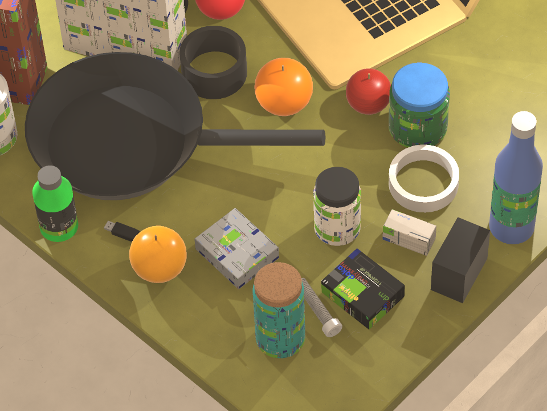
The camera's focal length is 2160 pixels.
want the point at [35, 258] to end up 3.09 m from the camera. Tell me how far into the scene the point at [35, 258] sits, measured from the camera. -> roughly 3.66 m
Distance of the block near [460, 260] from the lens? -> roughly 2.74 m
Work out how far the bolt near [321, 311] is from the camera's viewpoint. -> roughly 2.76 m
